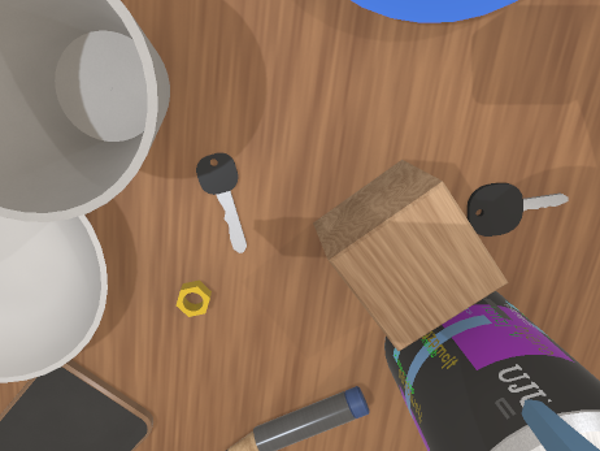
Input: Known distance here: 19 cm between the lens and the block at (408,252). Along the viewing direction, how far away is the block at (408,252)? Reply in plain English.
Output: It's 19 cm away.
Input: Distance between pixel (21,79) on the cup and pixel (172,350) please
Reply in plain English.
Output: I get 15.6 cm.
